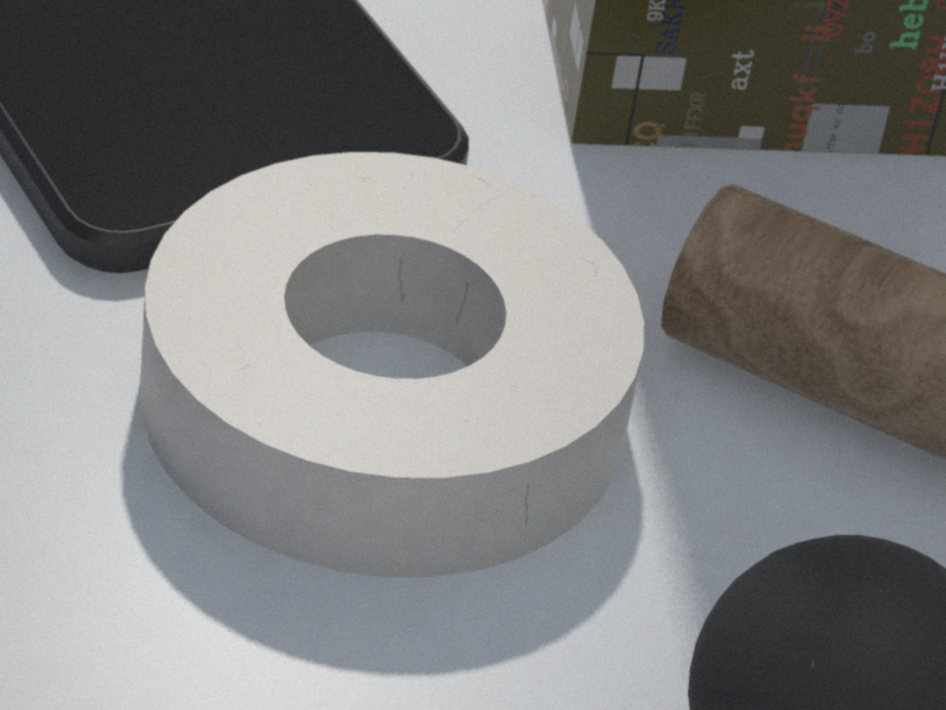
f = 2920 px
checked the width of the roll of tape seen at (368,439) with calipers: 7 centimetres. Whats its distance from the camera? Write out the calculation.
Physical size ≈ 7.0 cm, as given
Edge pixels: (143, 335), (633, 394)
Size in the image = √((633 − 143)² + (394 − 335)²) = 494 px
Depth = focal length × physical size / size in the image = 2920 × 7.0 / 494 = 41.4 cm
